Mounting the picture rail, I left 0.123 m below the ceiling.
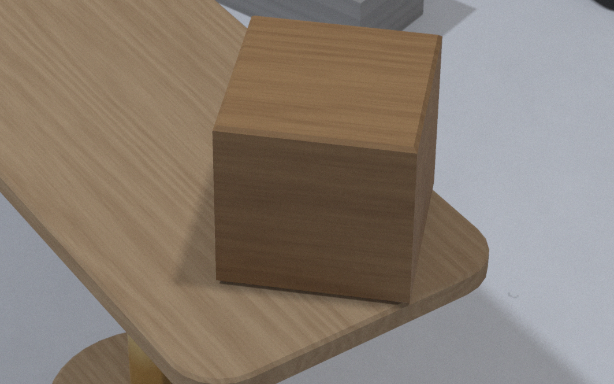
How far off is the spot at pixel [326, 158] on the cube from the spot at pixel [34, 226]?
About 0.101 m

